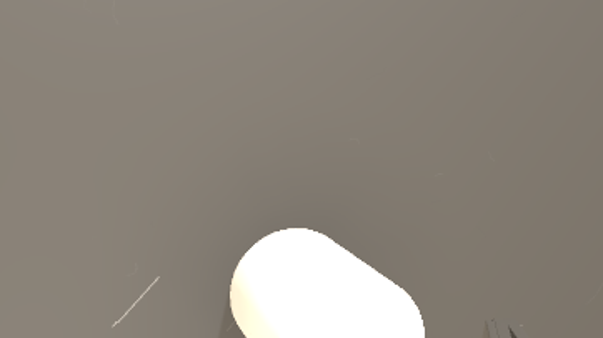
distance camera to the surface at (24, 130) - 8.3 inches
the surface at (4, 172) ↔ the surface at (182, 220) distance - 1.9 inches
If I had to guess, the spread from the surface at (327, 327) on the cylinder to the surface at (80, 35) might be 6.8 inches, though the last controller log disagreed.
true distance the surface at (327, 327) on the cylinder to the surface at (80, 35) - 3.8 inches
